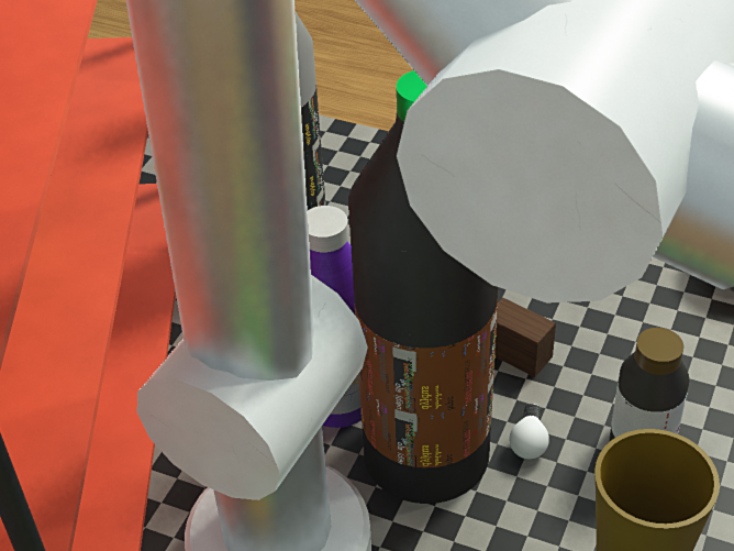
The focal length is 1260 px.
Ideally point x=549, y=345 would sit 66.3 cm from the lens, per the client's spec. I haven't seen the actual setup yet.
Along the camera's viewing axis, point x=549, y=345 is 92.4 cm out.
